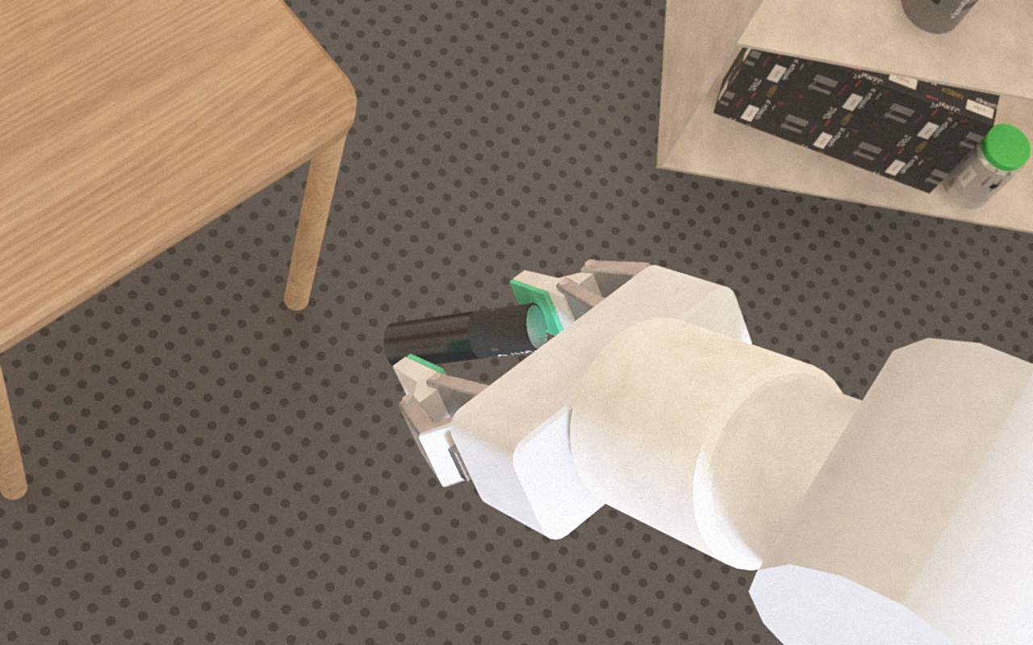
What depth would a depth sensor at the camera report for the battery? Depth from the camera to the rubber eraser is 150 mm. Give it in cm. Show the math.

Real size ≈ 2.0 cm
Edges: (461, 313), (468, 359)
Size in pixels = sqrt((468 - 461)^2 + (359 - 313)^2) = 47 px
Focal length ≈ 1700 px
Distance from the camera = focal length * real size / size in pixels = 1700 * 2.0 / 47 = 72.3 cm
